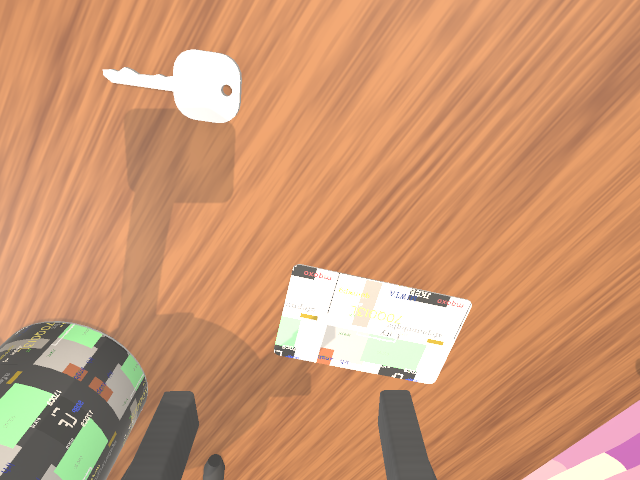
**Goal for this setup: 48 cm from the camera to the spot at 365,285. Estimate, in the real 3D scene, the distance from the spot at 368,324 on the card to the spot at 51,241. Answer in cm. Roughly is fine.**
15 cm

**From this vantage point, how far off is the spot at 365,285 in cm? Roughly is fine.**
18 cm

